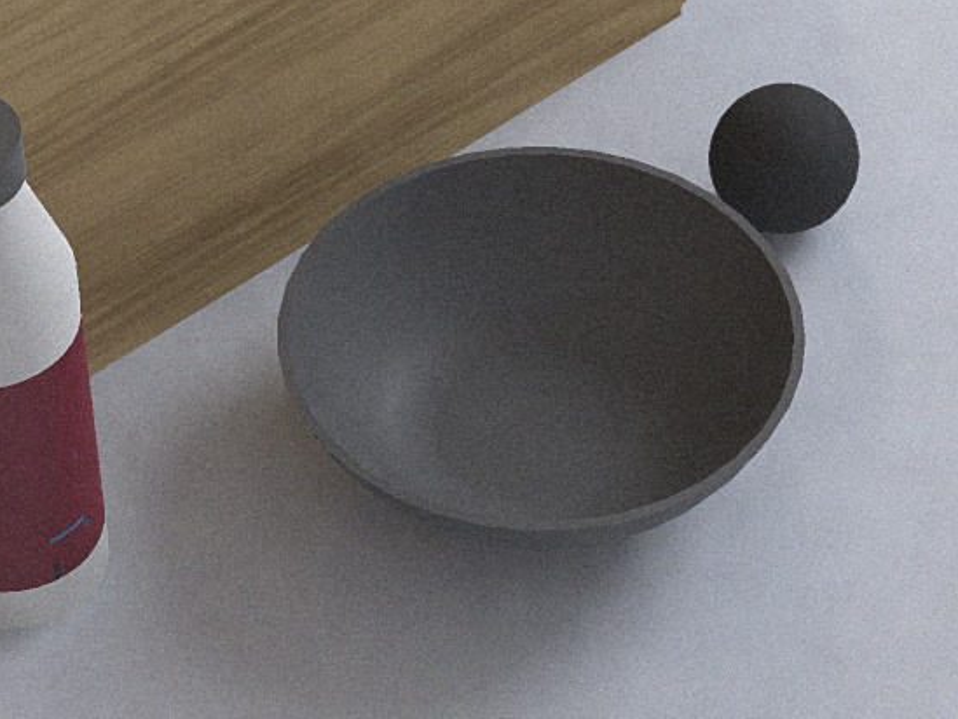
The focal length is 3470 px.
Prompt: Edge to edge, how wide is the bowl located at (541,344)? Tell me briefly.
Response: About 13.7 centimeters across.

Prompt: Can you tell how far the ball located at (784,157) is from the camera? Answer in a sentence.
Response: Its depth is about 96.3 centimeters.

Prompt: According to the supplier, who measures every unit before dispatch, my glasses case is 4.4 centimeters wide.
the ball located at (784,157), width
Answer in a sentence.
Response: I'd say 4.2 centimeters.

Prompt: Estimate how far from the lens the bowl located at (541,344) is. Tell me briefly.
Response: Looks like 95.7 centimeters.

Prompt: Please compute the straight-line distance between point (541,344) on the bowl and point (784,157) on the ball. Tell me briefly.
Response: Estimated: 8.5 centimeters.

